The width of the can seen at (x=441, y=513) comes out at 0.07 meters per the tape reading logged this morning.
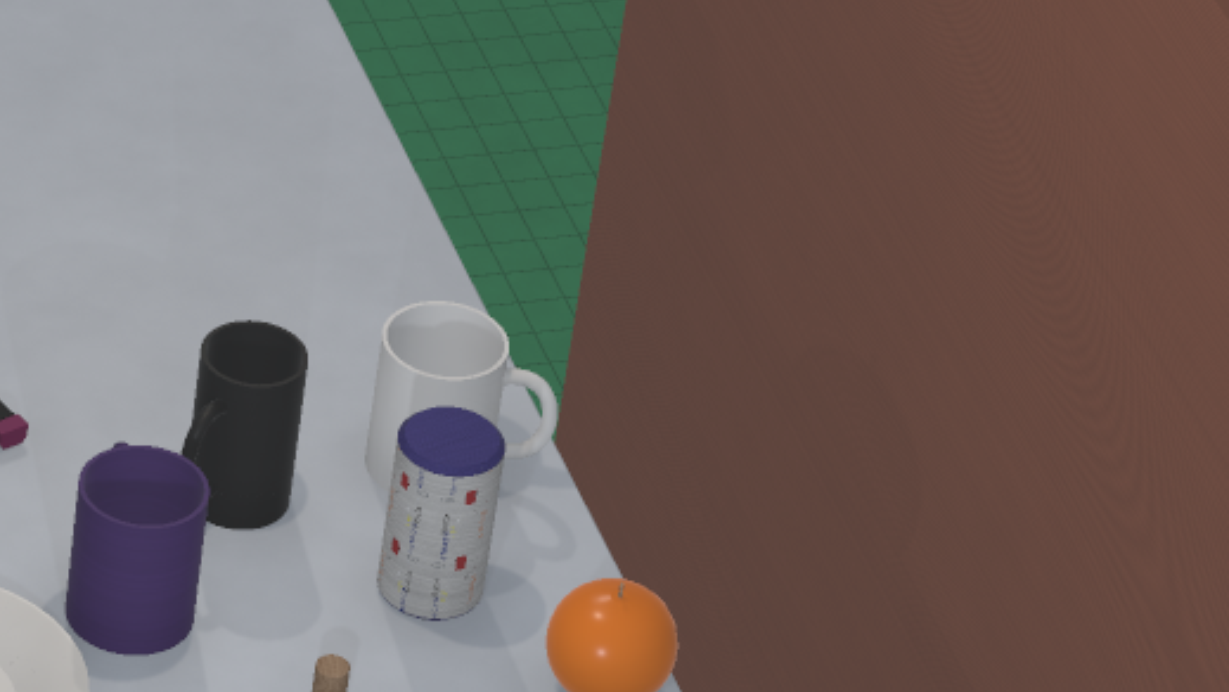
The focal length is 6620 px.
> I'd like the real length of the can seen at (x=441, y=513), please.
0.15 meters end to end.
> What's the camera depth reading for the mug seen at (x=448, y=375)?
That's 4.63 meters.
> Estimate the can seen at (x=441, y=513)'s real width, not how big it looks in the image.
0.07 meters wide.
